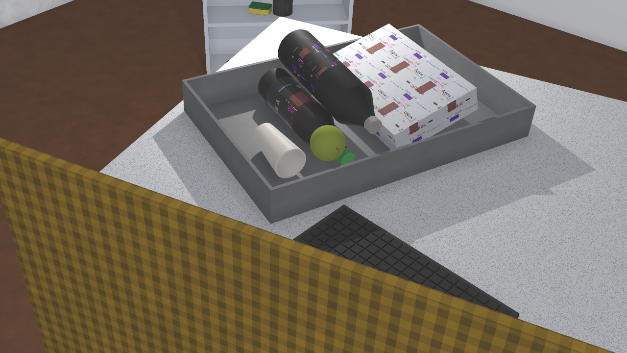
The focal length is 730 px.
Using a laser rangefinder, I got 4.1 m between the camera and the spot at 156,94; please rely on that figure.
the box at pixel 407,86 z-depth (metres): 1.9
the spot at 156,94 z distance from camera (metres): 4.1
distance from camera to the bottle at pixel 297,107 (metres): 1.9
